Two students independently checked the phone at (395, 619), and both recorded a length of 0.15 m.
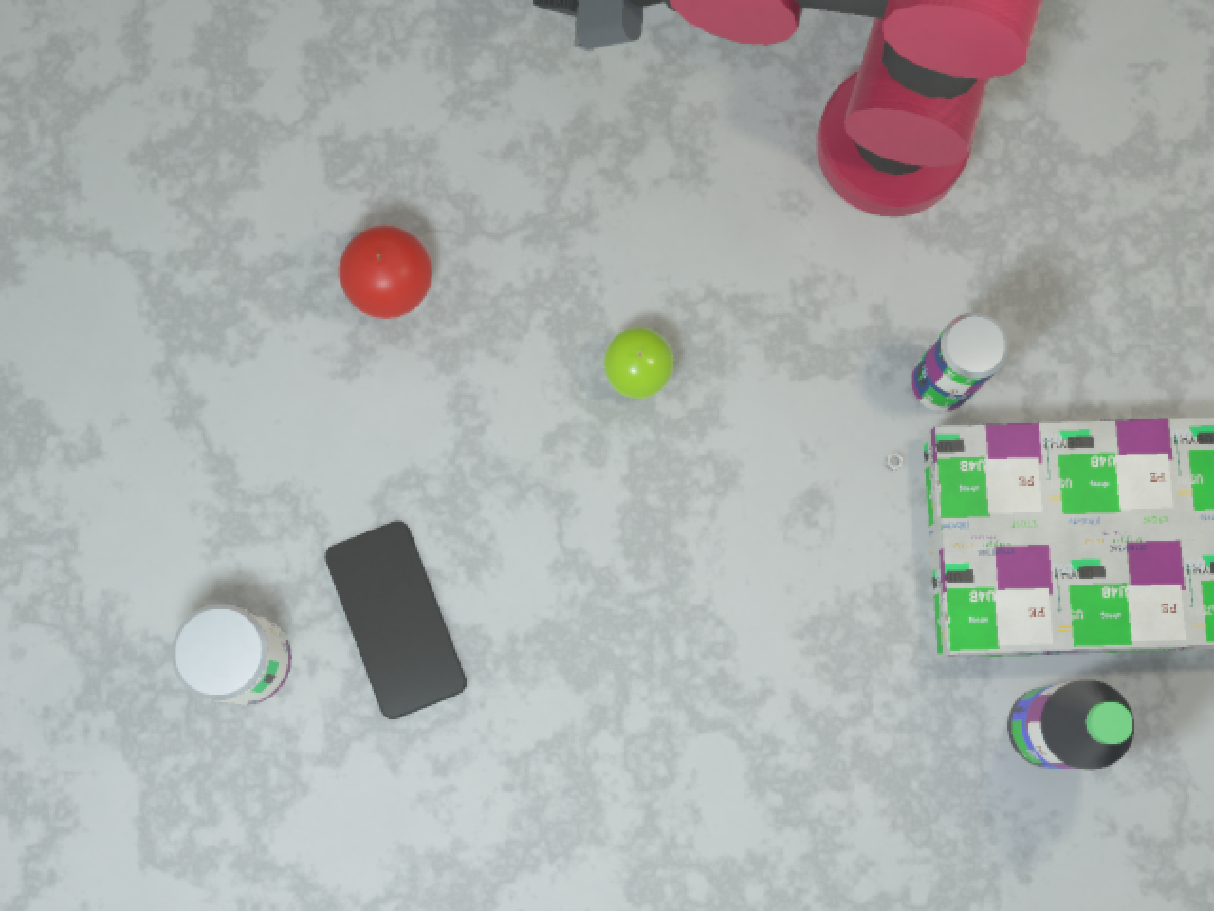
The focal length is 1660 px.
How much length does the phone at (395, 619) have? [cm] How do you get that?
Actual span ≈ 15.0 cm, as given
There's nothing to calculate: the length is 15.0 cm.
